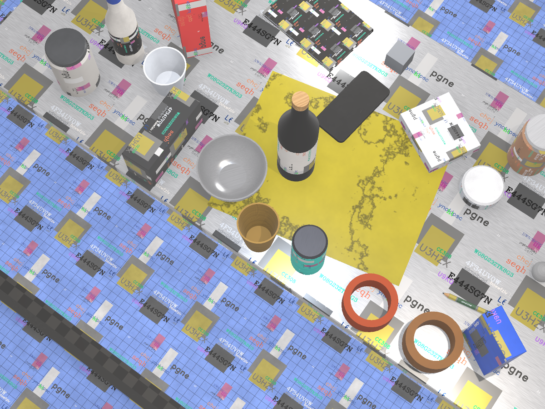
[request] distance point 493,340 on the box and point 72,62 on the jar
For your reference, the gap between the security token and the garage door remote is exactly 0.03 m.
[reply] Approximately 0.94 m.
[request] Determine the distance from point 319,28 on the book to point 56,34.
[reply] Approximately 0.54 m.
